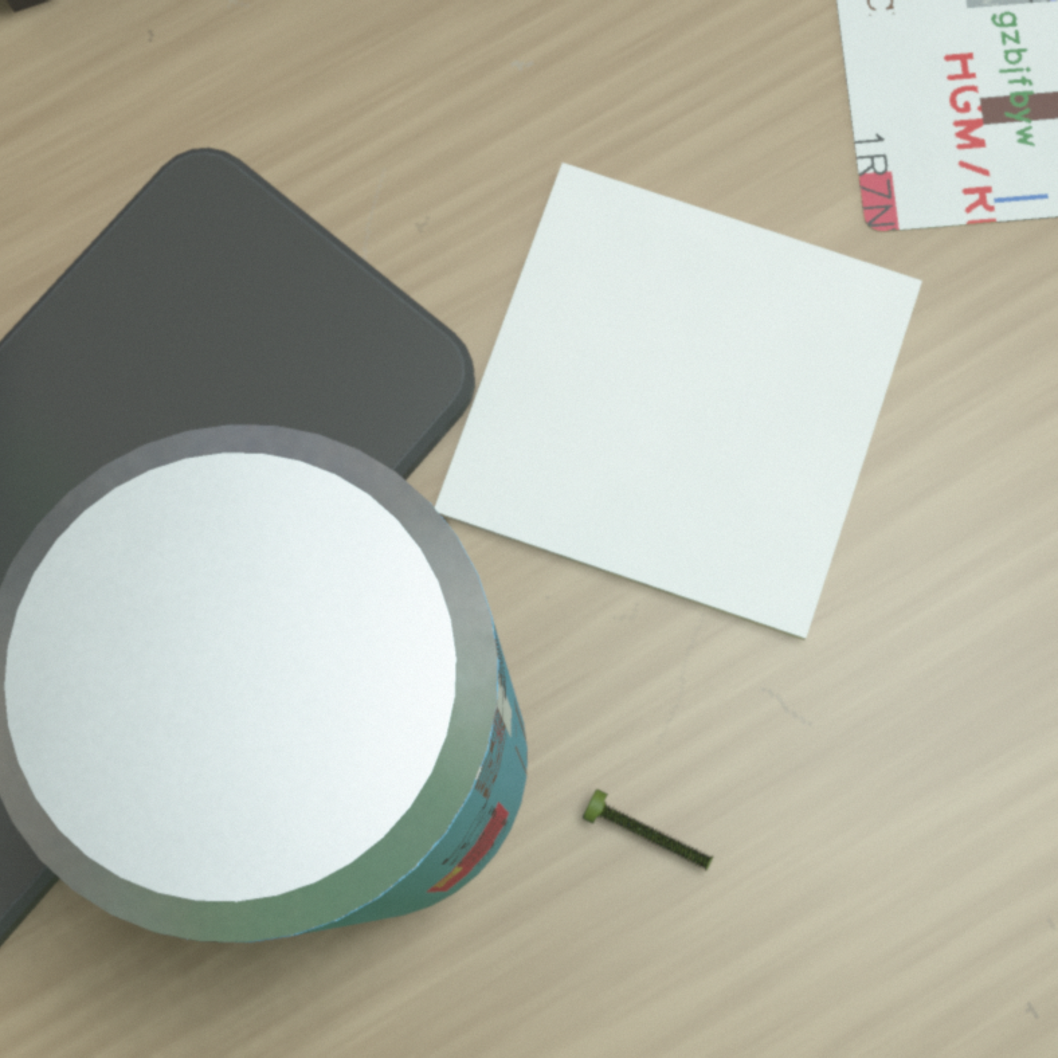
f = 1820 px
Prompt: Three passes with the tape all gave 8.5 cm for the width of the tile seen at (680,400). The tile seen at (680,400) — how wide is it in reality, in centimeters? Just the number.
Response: 8.5

